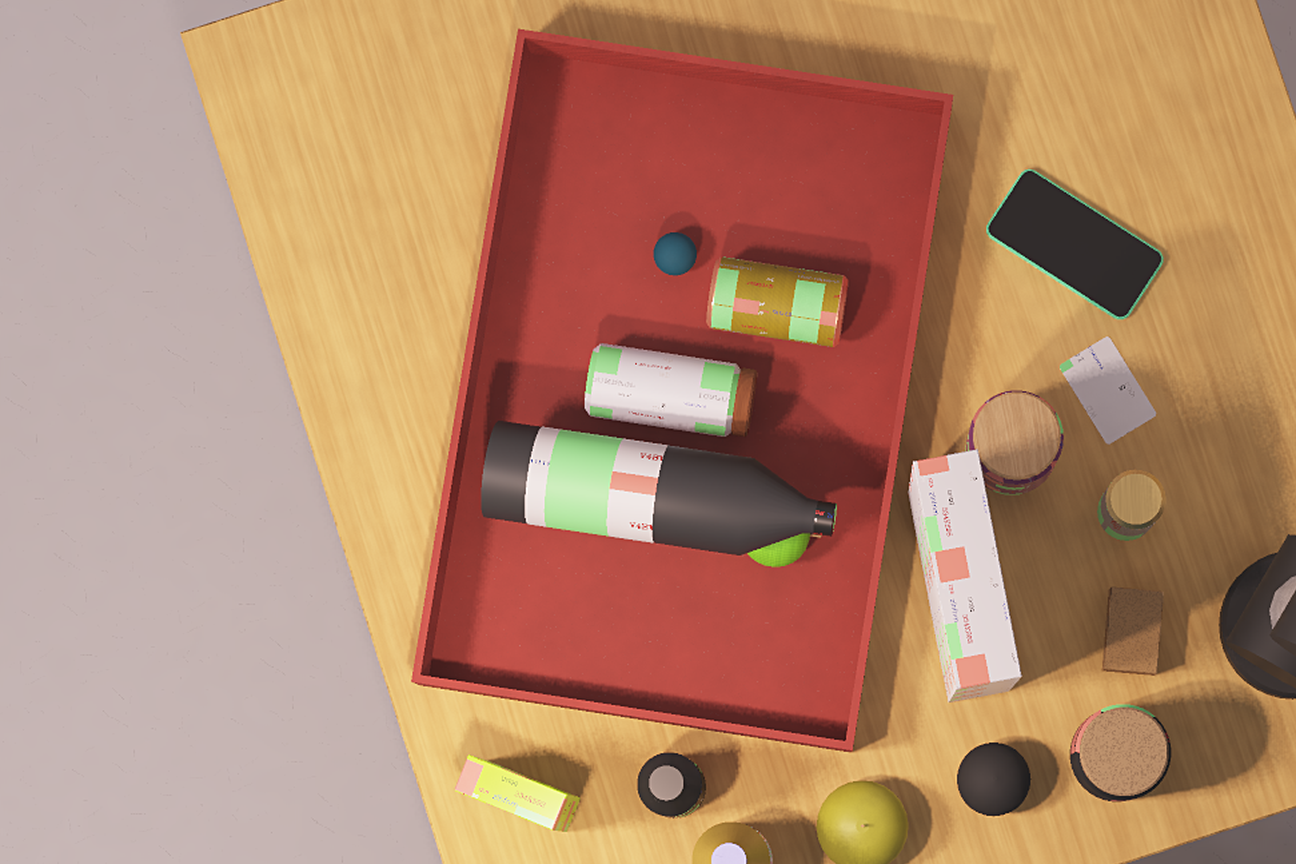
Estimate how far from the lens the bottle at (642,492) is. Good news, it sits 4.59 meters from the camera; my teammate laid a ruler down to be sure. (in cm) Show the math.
Depth = 459.0 cm (from the question)
Answer: 459.0 cm
